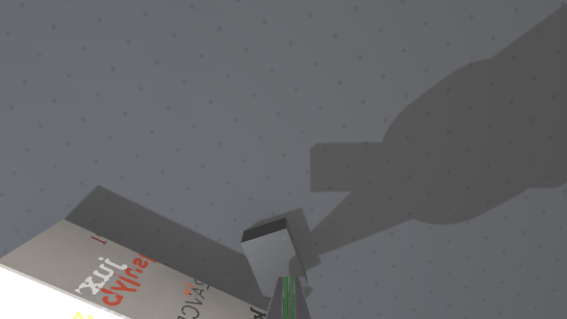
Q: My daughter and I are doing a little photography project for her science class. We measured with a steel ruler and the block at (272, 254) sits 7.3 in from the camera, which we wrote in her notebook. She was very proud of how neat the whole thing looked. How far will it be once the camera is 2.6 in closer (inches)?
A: 4.7
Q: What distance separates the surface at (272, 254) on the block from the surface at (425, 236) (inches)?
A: 4.1
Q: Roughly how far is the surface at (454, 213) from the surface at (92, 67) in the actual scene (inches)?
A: 9.5
